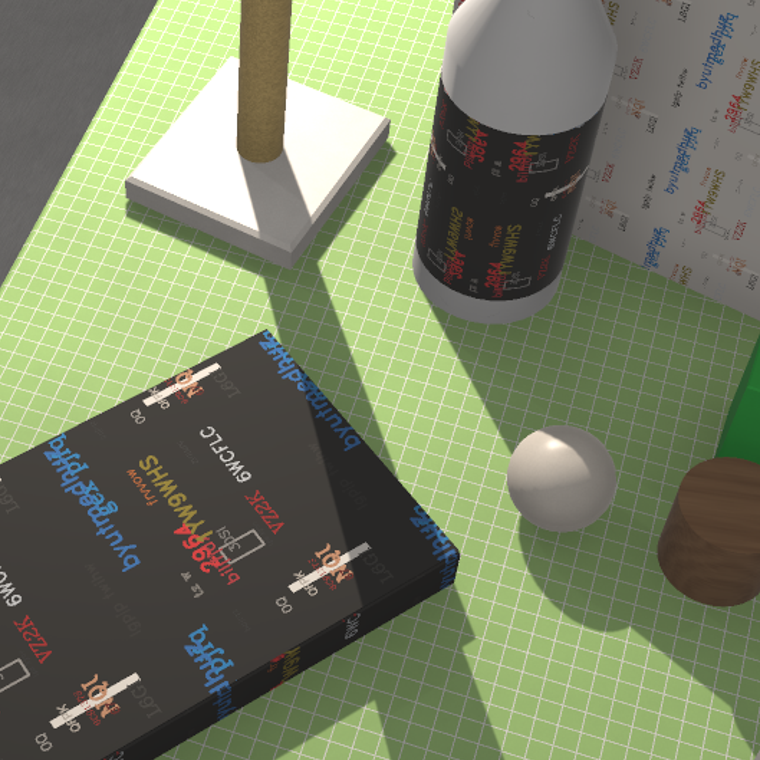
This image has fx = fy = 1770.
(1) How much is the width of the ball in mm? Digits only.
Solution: 39
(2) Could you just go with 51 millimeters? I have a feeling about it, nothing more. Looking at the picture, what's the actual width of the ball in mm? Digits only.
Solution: 39
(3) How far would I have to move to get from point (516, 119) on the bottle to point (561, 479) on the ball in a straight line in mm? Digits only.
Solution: 131
